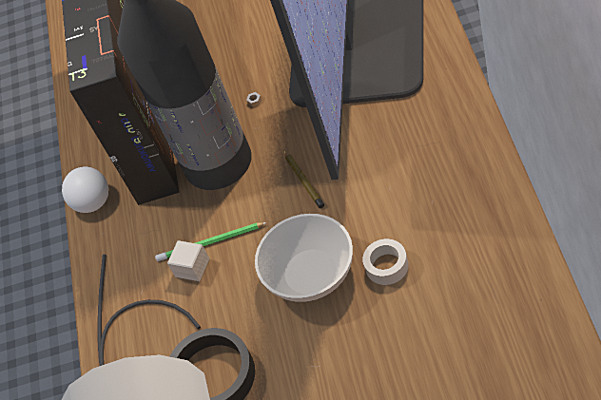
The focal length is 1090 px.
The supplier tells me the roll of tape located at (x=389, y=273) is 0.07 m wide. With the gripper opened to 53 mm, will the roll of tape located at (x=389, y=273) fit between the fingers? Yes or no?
No.

